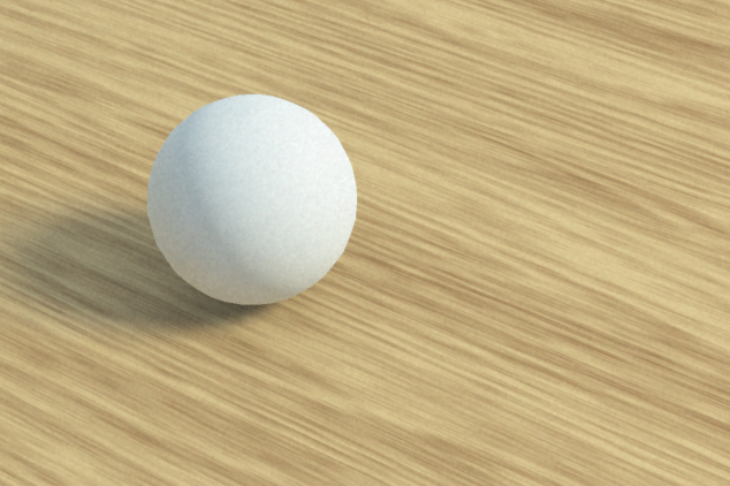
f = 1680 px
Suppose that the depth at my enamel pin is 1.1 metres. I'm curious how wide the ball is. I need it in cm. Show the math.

Depth ≈ 33.4 cm
Endpoints: (147, 199), (356, 199)
Size in the image = 356 − 147 = 209 px
Actual size = depth × size in the image ÷ focal length = 33.4 × 209 ÷ 1680 = 4.2 cm
